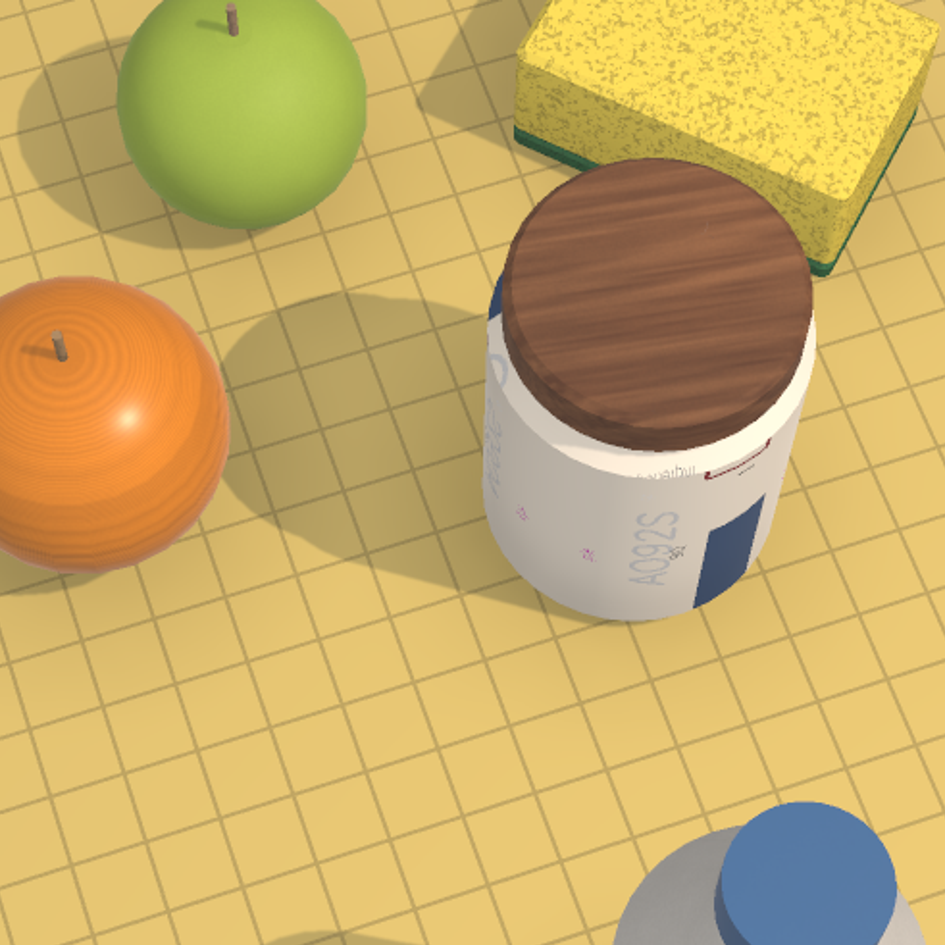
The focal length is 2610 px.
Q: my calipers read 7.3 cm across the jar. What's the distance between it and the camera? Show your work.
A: True span = 7.3 cm (given)
Edge pixels: (488, 350), (796, 427)
Span in the image = √((796 − 488)² + (427 − 350)²) = 317 px
Distance = focal length × true span / span in the image = 2610 × 7.3 / 317 = 60.1 cm
